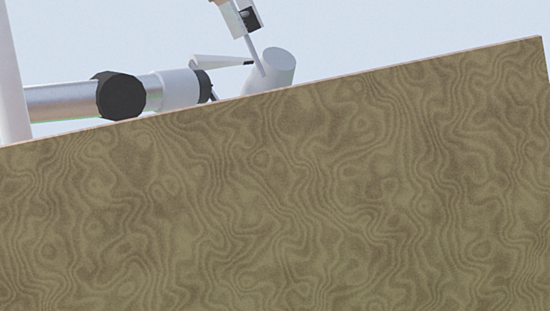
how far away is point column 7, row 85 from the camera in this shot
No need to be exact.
around 2.9 m
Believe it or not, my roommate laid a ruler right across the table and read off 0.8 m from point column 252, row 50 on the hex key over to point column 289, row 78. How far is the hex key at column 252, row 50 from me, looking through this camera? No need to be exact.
around 2.8 m
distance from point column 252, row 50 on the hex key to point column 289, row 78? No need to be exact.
0.8 m
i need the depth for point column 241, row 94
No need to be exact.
around 3.6 m
